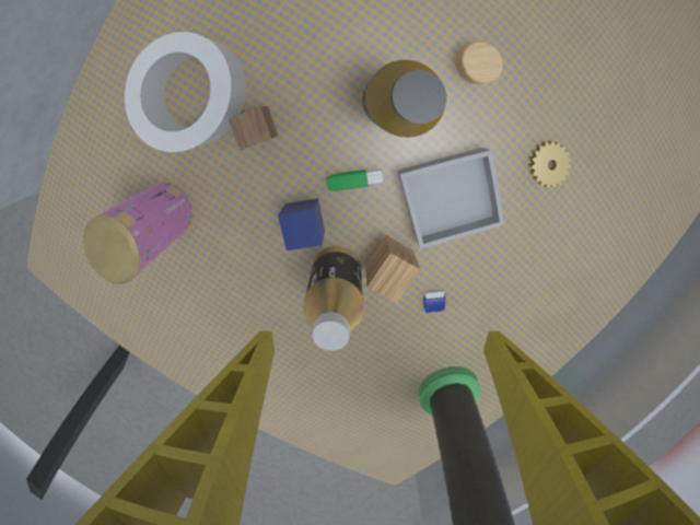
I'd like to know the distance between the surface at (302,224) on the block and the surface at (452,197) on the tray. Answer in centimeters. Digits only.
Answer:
15.8
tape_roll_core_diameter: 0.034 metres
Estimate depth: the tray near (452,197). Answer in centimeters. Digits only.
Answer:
35.5
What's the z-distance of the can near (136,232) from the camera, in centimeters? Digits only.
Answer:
25.7
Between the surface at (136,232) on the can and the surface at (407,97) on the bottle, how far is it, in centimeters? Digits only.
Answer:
23.5
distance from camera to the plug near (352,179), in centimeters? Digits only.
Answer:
33.7
